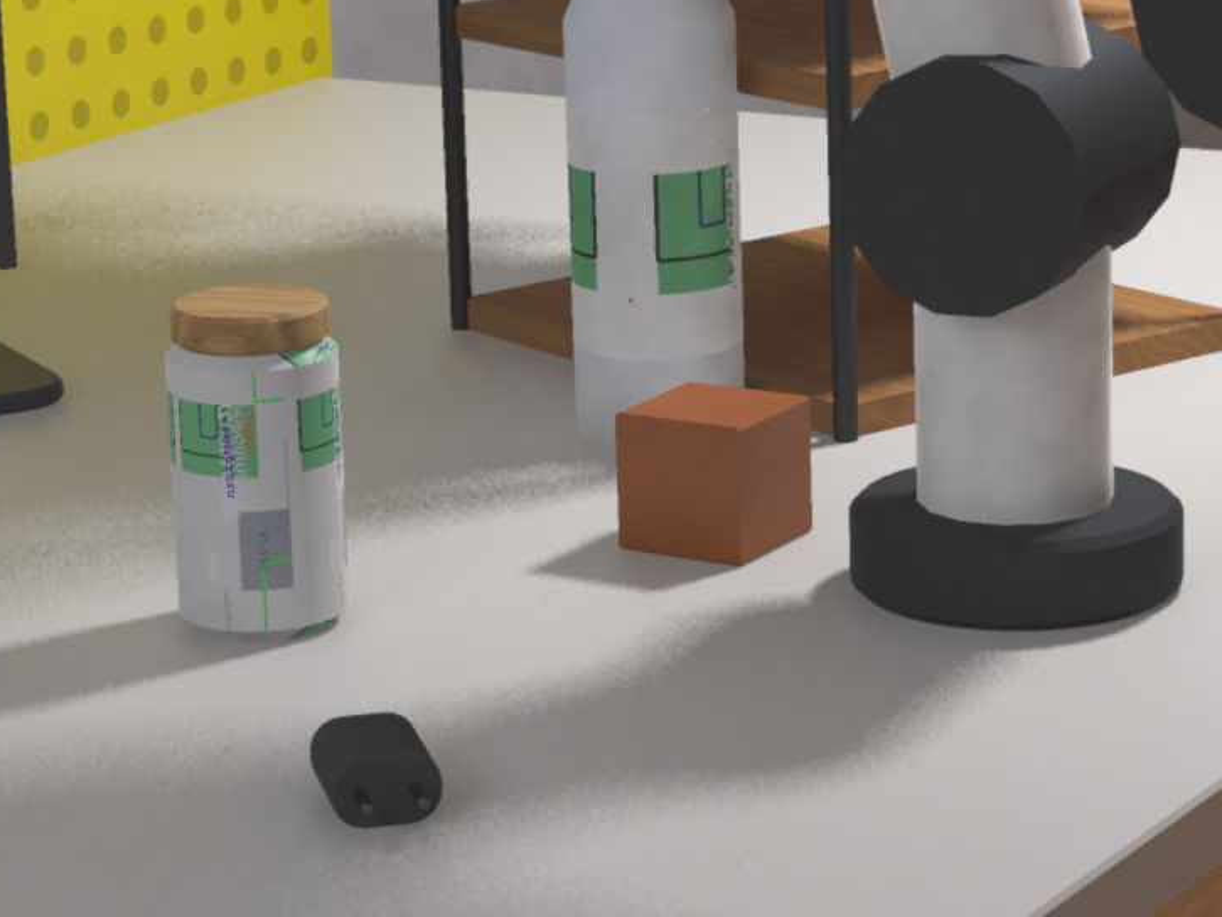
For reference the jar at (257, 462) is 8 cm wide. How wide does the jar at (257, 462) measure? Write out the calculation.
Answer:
Real size ≈ 8.0 cm (your figure)
There's nothing to calculate: the width is 8.0 cm.
